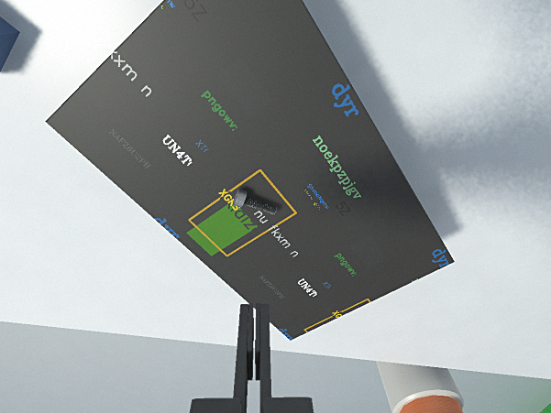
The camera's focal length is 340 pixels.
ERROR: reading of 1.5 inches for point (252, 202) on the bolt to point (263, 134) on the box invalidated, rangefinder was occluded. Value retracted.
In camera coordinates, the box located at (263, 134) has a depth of 8.1 inches.
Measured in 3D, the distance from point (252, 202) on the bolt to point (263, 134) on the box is 1.8 inches.
